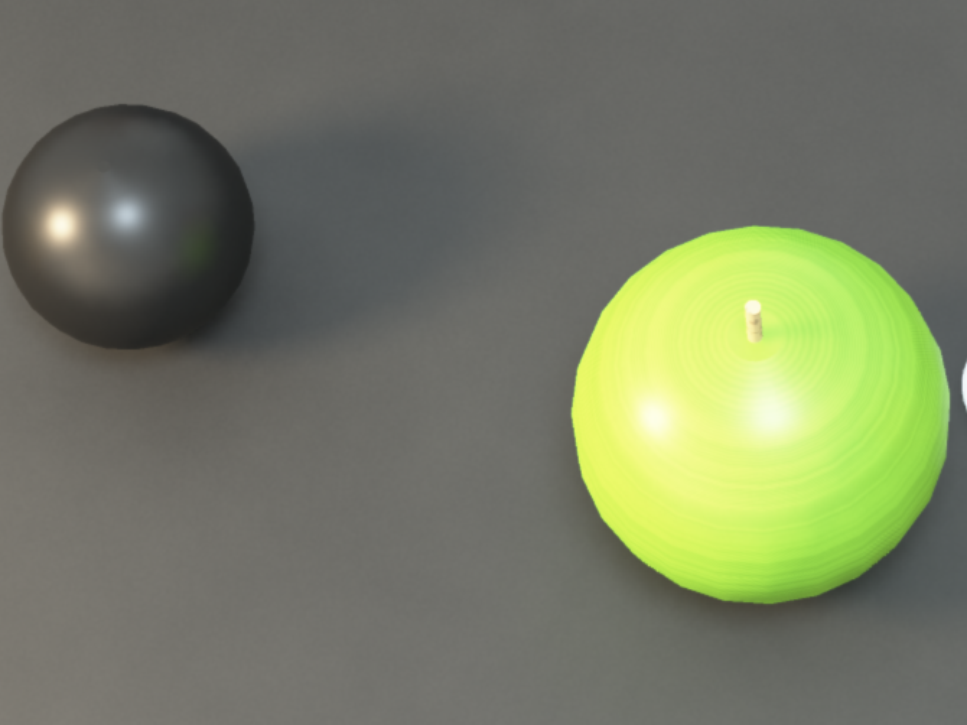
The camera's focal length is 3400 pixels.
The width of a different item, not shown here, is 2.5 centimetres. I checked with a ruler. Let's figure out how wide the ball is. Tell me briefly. roughly 4.2 centimetres
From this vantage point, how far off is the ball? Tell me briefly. Maybe 57.2 centimetres.
